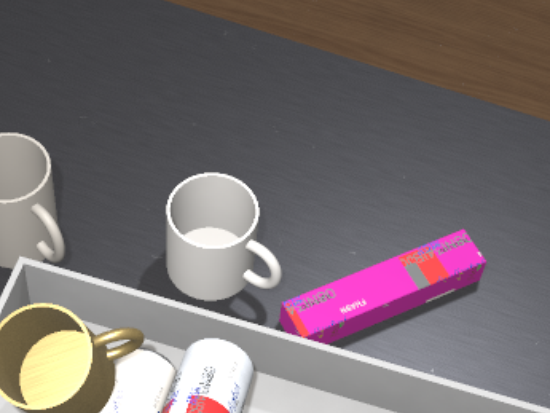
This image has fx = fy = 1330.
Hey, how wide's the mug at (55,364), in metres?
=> 0.111 m
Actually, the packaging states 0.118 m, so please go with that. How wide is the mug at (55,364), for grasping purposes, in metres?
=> 0.118 m
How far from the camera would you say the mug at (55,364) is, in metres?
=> 1.215 m
